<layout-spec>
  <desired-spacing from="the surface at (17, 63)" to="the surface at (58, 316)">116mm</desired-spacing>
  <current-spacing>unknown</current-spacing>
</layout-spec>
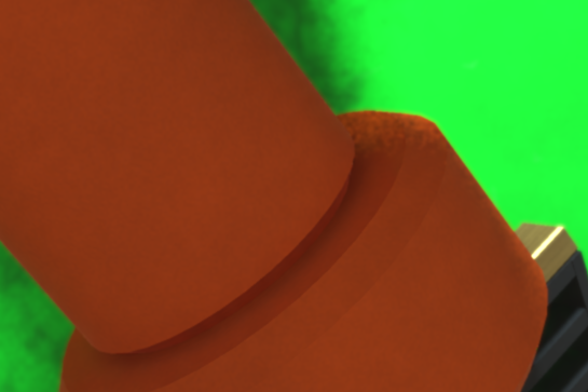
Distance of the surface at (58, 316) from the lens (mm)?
Around 439mm.
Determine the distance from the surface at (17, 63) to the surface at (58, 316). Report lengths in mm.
They're about 232mm apart.
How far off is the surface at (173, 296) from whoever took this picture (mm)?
About 230mm from the camera.
